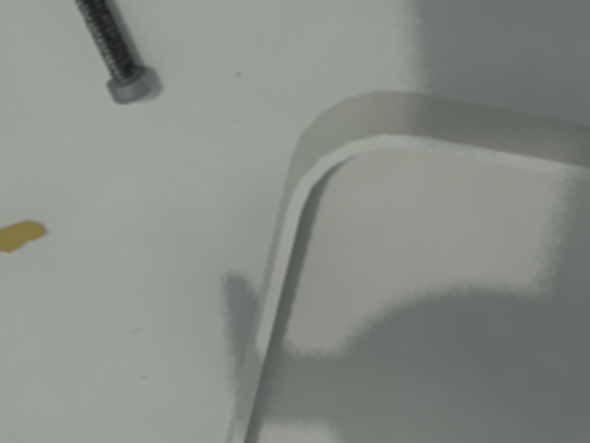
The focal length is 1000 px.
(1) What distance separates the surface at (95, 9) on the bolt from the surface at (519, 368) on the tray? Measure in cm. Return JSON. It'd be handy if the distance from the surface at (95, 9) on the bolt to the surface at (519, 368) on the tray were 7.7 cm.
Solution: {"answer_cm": 13.8}
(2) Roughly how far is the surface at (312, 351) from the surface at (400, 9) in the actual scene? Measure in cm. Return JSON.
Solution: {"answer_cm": 9.2}
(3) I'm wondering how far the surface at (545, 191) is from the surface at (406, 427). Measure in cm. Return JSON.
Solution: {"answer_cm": 8.1}
